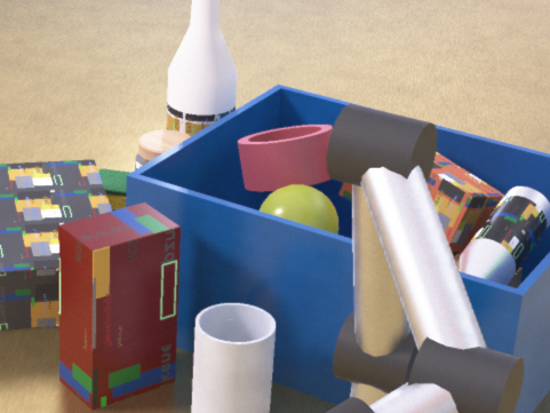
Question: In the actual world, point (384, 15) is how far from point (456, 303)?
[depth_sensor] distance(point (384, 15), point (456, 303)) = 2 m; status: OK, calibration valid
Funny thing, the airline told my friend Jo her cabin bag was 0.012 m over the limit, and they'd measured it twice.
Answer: 2 m

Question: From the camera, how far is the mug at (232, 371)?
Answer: 1.76 m

